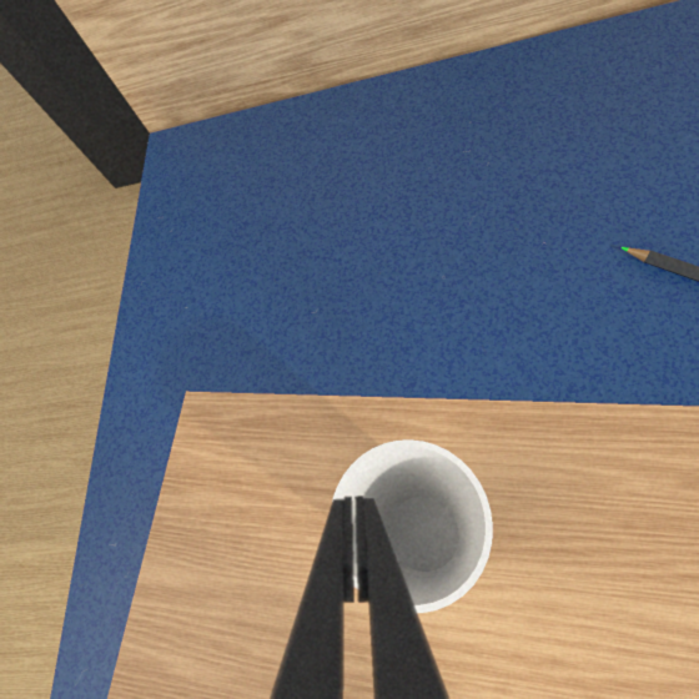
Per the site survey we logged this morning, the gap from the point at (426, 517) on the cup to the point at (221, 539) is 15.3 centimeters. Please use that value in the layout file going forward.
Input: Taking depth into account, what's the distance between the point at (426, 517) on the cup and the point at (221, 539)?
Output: It comes to 15.3 centimeters.
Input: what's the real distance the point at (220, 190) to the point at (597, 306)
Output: I get 39.1 centimeters.
